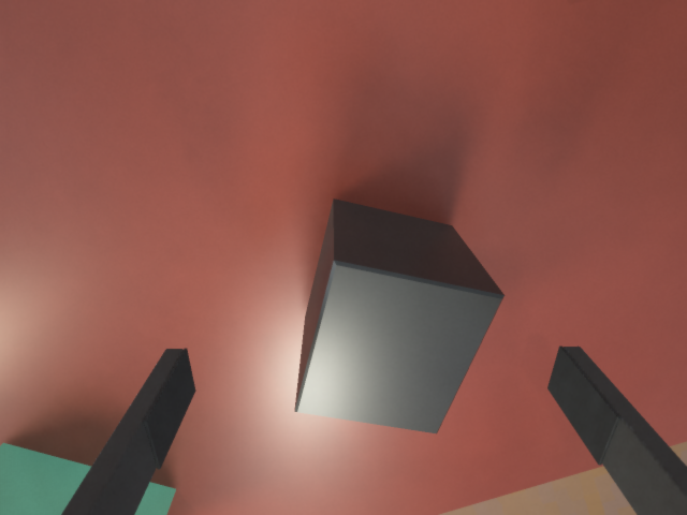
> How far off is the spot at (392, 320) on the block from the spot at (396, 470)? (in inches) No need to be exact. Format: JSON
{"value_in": 6}
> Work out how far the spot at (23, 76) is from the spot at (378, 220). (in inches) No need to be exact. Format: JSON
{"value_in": 5}
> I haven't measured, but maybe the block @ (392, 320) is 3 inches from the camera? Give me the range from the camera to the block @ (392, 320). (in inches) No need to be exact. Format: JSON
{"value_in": 4}
